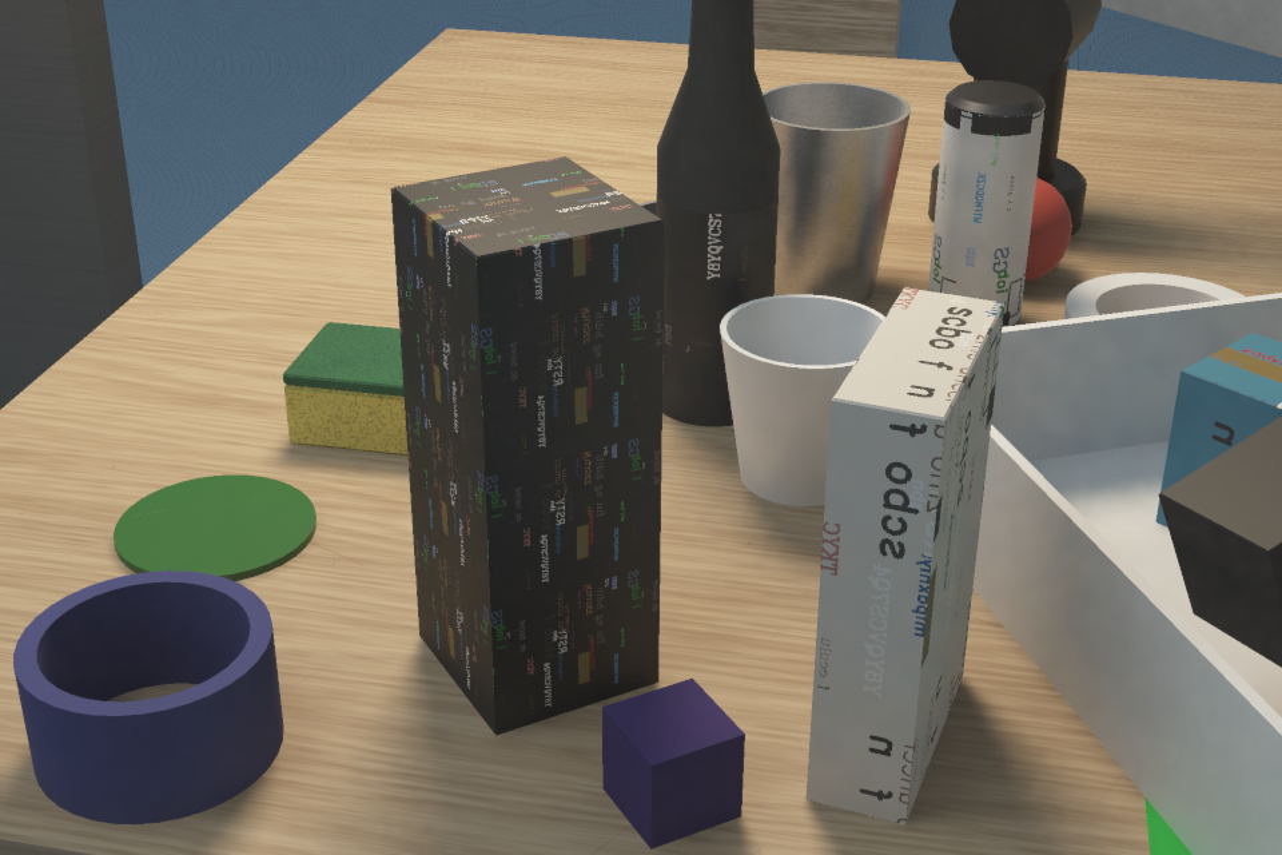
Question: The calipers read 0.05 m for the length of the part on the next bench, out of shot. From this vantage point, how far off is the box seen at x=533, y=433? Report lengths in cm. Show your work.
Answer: Actual span ~ 21.1 cm
Opposite edges: (524, 163), (560, 714)
Apparent span = sqrt((560 - 524)**2 + (714 - 163)**2) = 552 px
Focal length ~ 1760 px
Depth = focal length * actual span / apparent span = 1760 * 21.1 / 552 = 67.3 cm
